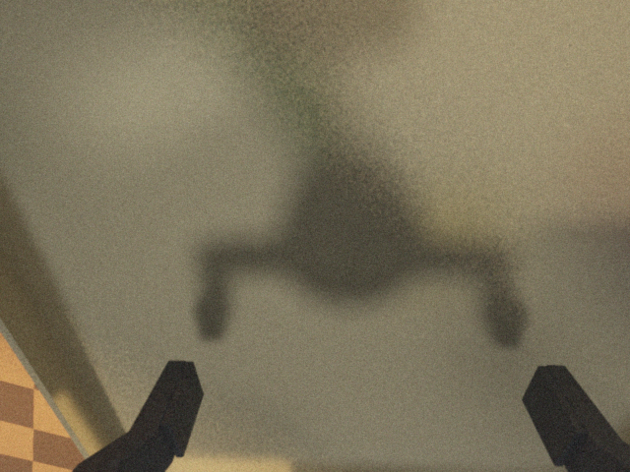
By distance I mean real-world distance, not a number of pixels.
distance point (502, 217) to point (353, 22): 5.9 cm
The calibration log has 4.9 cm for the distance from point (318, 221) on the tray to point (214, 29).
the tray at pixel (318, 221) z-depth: 9.4 cm
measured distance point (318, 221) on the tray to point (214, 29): 4.9 cm
